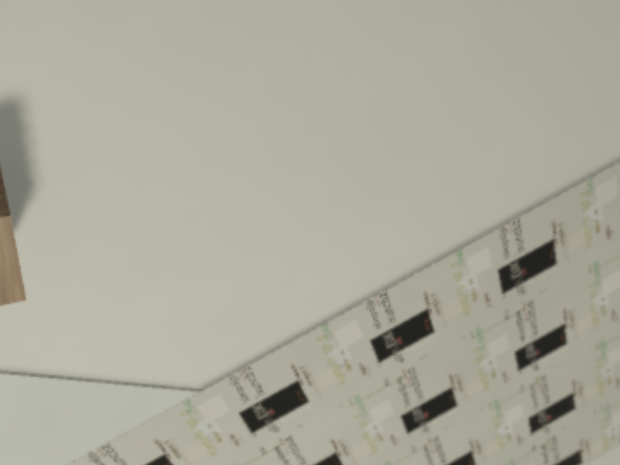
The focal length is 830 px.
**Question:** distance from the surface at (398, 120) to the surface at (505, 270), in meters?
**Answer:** 0.096

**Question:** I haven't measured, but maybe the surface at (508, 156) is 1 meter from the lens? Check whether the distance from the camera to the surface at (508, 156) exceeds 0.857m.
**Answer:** no

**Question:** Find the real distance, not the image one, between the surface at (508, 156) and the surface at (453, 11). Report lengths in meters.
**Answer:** 0.067

